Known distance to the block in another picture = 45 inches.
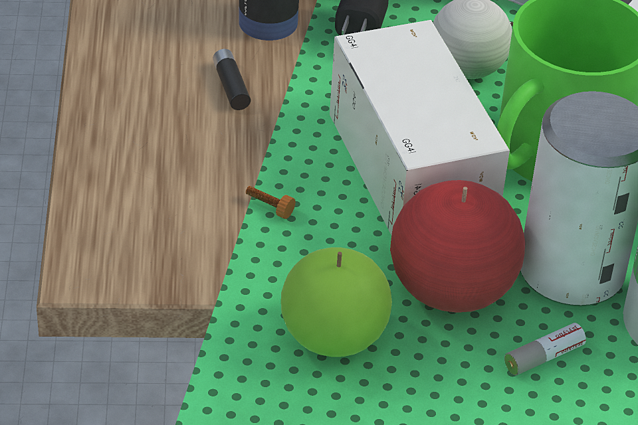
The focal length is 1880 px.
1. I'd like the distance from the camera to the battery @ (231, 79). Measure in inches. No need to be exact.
50 inches
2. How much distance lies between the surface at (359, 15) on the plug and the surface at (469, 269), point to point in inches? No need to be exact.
11 inches
